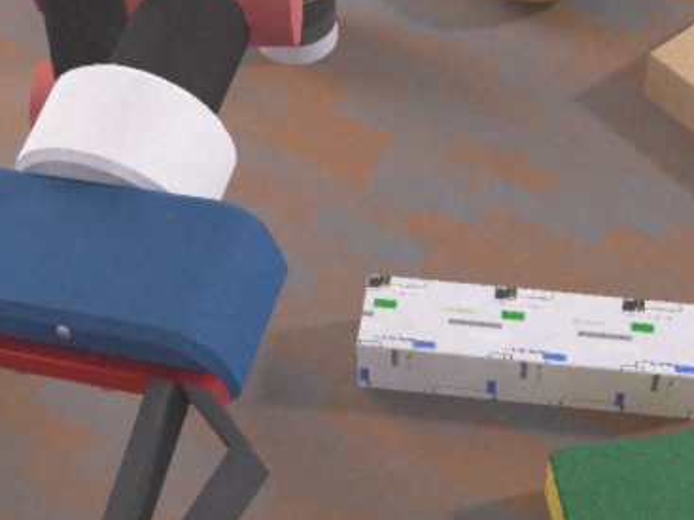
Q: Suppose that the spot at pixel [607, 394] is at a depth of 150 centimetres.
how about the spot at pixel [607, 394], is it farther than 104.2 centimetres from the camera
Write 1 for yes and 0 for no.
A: 1
